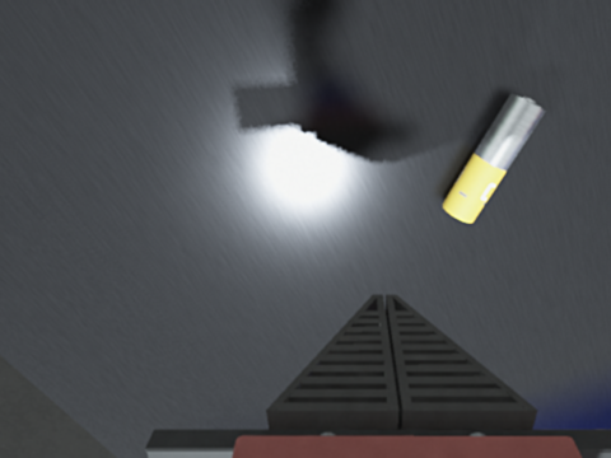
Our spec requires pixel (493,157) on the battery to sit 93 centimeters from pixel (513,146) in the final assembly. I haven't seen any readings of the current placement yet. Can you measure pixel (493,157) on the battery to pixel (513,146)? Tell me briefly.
Taking depth into account, pixel (493,157) on the battery and pixel (513,146) are 1 centimeter apart.
